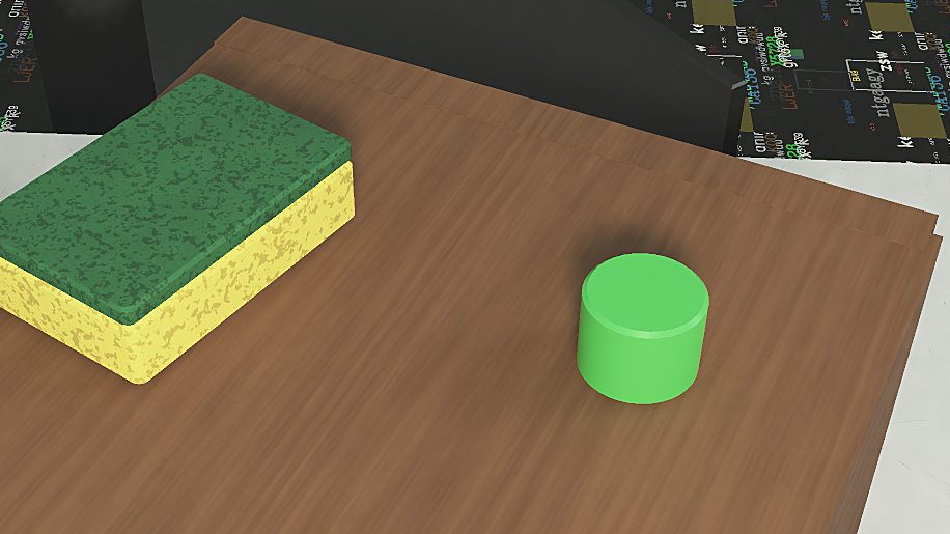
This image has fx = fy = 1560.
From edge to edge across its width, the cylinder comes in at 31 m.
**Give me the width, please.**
That 31 m doesn't fit this picture. I'd estimate 31 mm.

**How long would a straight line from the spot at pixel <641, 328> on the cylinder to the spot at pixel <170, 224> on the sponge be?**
123 mm

